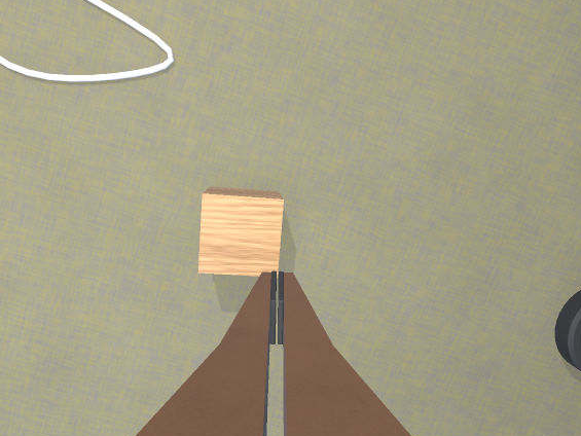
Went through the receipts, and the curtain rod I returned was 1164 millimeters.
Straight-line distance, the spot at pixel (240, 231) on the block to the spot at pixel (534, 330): 302 millimeters.
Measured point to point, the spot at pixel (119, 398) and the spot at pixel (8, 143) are 241 millimeters apart.
